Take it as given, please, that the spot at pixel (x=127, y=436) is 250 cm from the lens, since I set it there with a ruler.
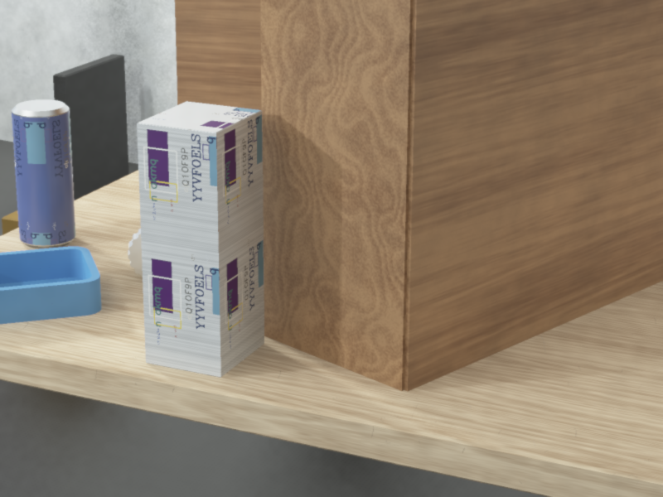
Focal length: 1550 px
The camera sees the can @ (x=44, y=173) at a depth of 122 cm.
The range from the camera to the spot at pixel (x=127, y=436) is 250 cm.
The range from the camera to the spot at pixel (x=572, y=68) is 103 cm.
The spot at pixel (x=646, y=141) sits 112 cm from the camera.
